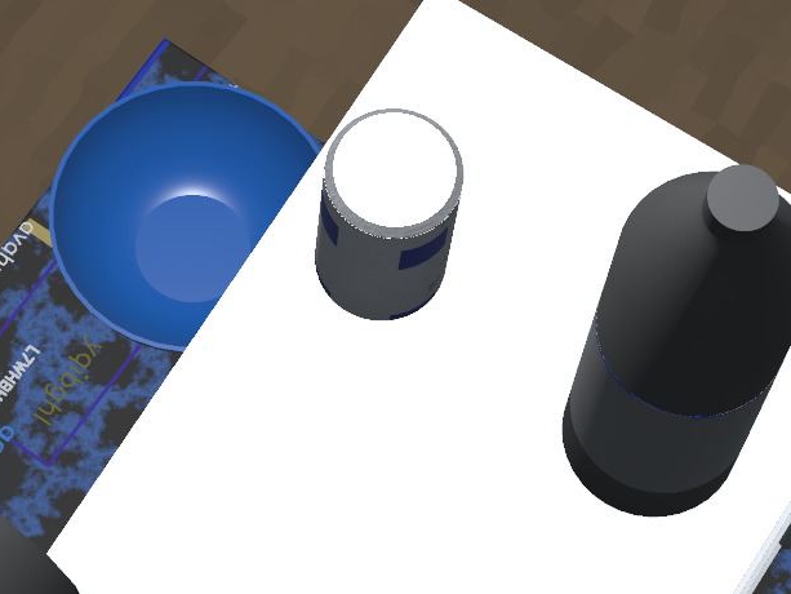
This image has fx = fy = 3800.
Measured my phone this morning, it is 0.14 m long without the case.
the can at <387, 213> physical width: 0.06 m.
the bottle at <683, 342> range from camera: 1.64 m.
